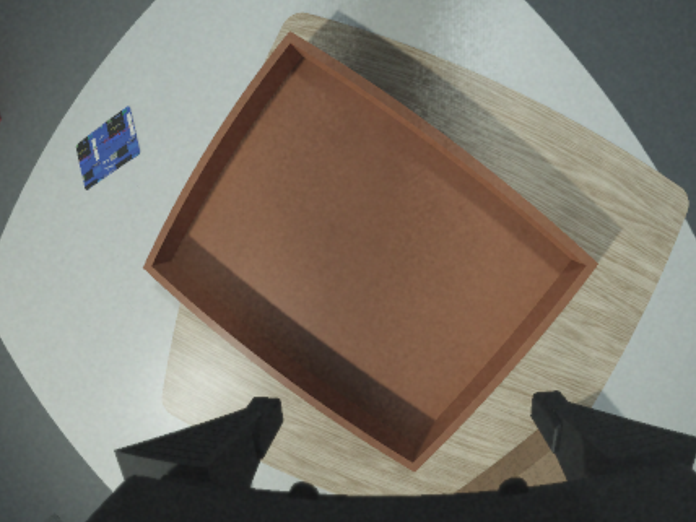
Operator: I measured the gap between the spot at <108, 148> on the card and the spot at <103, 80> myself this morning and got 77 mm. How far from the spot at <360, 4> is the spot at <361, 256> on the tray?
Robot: 214 mm
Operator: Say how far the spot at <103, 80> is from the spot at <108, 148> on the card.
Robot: 77 mm
